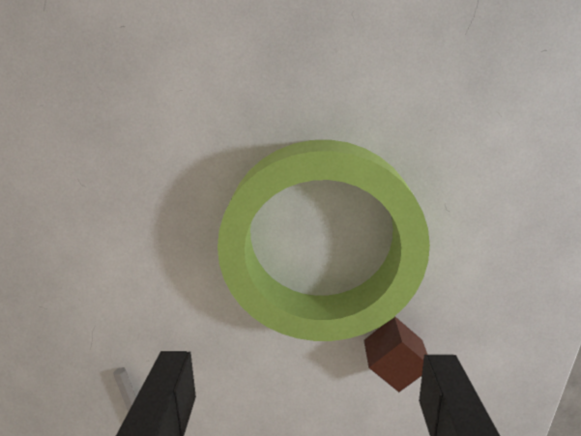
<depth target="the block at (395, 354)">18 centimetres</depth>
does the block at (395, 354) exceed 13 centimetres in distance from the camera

yes

